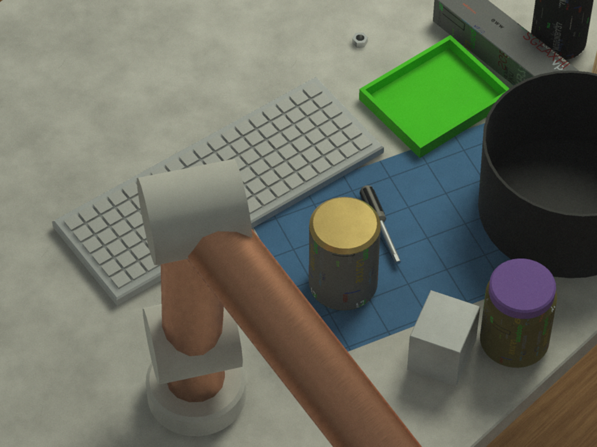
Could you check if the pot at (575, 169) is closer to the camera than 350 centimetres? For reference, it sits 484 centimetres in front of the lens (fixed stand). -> No.
